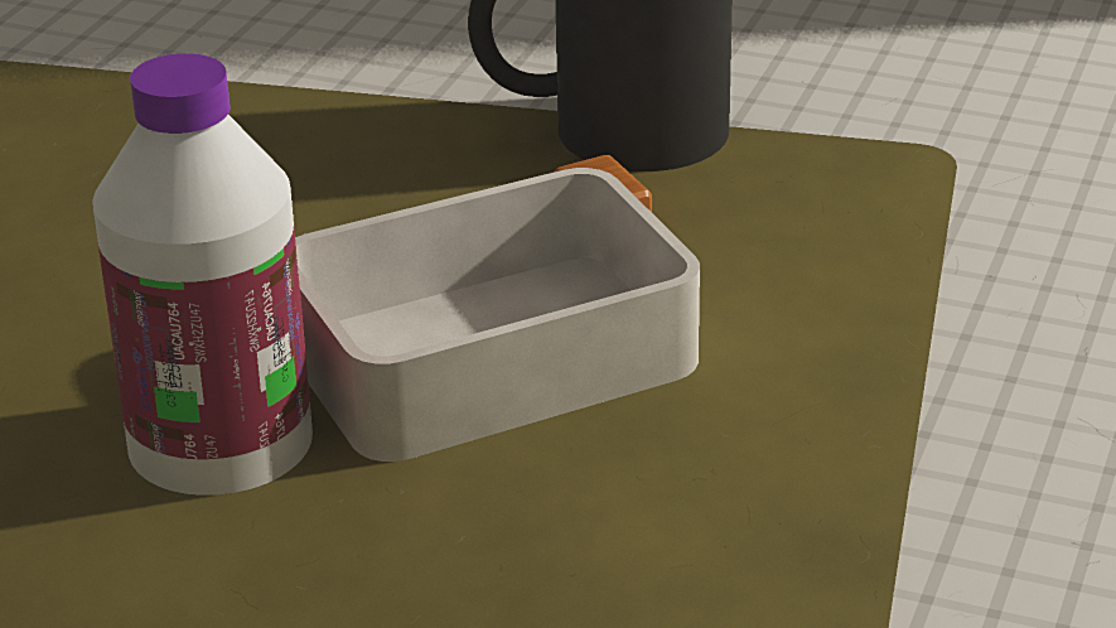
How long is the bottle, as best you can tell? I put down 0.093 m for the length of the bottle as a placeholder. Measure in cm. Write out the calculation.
Distance from the camera ≈ 78.5 cm
Endpoints: (172, 54), (231, 493)
Size in pixels = √((231 − 172)² + (493 − 54)²) = 443 px
Focal length ≈ 2390 px
Actual size = distance from the camera × size in pixels / focal length = 78.5 × 443 / 2390 = 14.6 cm
